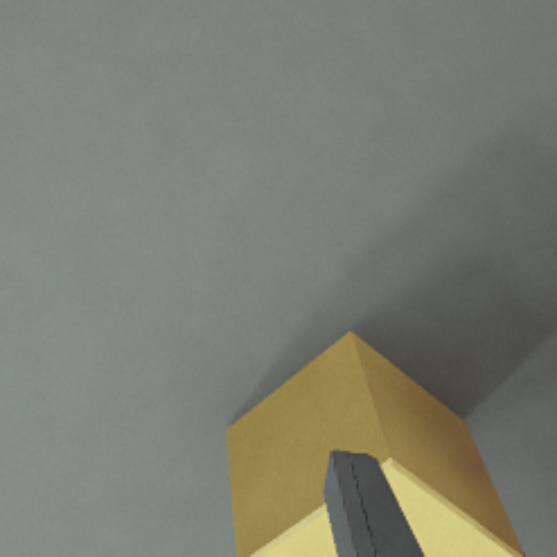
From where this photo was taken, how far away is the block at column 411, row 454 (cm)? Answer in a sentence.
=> The camera is separated from the block at column 411, row 454 by 18.2 centimeters.
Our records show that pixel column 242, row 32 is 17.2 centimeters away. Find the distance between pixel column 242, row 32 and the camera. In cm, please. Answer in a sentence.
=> The z-distance from the camera to pixel column 242, row 32 is 17.2 centimeters.
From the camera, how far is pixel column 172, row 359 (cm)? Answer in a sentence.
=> Pixel column 172, row 359 has a depth from the camera of 21.8 centimeters.
